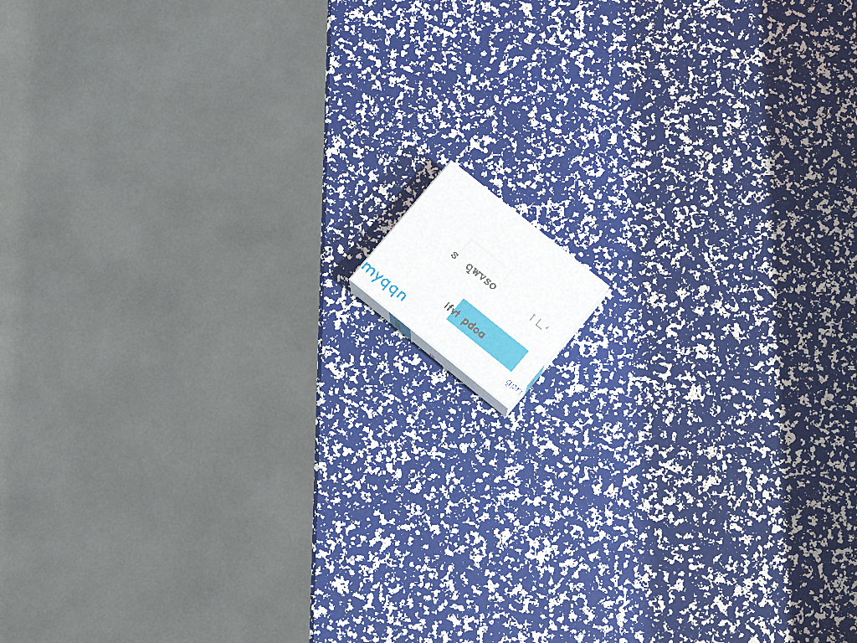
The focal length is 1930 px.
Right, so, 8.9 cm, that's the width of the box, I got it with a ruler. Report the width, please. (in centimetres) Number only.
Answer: 8.9
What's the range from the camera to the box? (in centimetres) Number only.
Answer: 82.5
